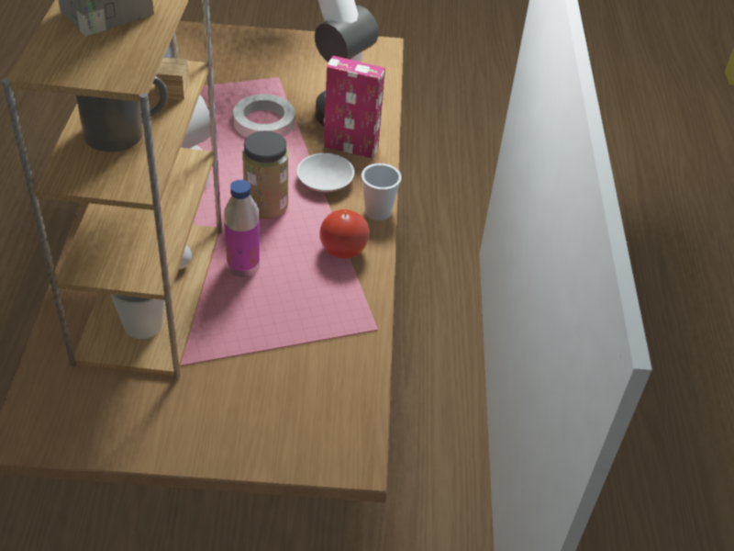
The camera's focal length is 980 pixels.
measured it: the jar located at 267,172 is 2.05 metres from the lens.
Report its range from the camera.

2.05 metres.

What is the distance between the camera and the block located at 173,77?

1.7 metres.

